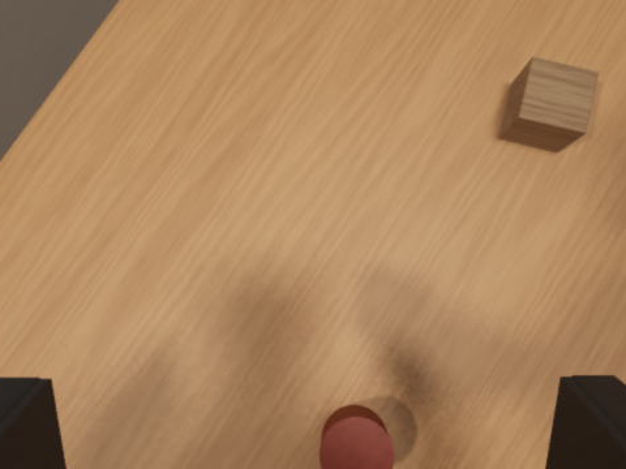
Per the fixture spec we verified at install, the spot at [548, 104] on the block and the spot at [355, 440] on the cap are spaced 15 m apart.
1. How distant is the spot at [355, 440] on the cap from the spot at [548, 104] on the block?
15 m can't be right. It looks like about 14.9 cm.
